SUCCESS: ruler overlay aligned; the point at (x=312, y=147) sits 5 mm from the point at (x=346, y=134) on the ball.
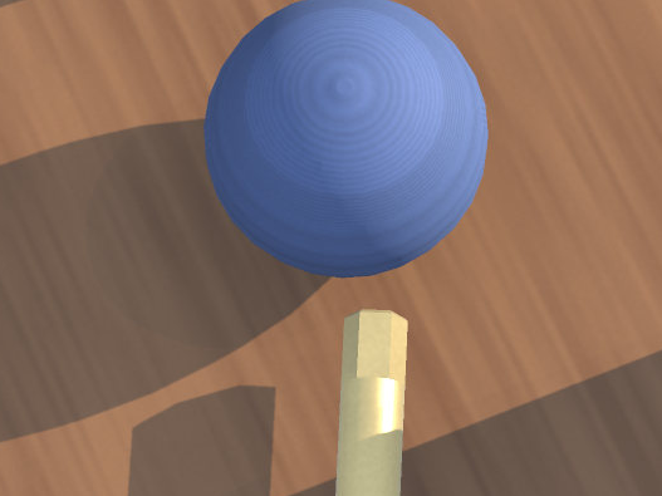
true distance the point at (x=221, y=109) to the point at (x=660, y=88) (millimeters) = 73
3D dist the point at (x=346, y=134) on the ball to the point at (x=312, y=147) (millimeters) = 5
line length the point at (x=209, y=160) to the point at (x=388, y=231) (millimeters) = 29
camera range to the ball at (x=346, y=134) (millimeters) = 423
